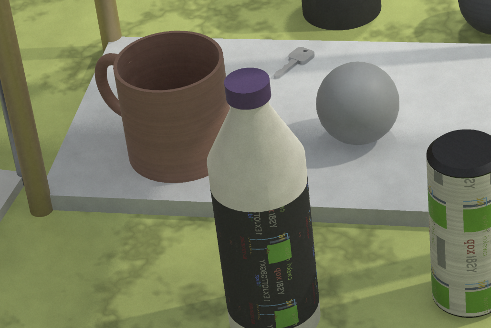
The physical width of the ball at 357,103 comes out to 6.5 cm.
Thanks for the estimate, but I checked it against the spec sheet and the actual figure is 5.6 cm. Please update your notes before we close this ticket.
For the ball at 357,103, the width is 5.6 cm.
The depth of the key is 124.3 cm.
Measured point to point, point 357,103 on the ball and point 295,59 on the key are 13.7 cm apart.
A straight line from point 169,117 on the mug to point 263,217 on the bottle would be 17.2 cm long.
